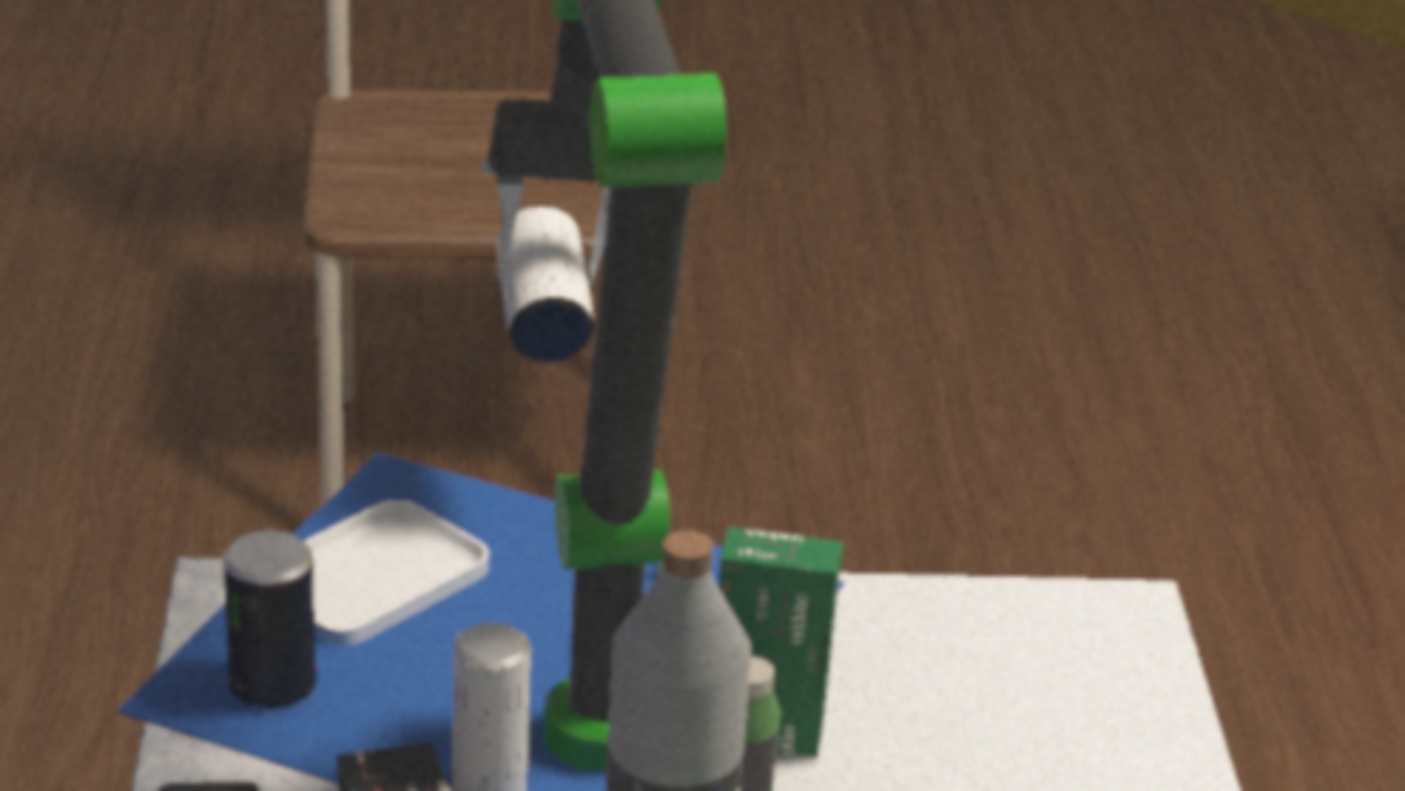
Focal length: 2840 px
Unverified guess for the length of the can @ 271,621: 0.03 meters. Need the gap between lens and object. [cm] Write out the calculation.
Physical size ~ 13.2 cm
Opposite edges: (266, 532), (275, 709)
Size in the image = sqrt((275 - 266)**2 + (709 - 532)**2) = 177 px
Distance = focal length * physical size / size in the image = 2840 * 13.2 / 177 = 211.8 cm
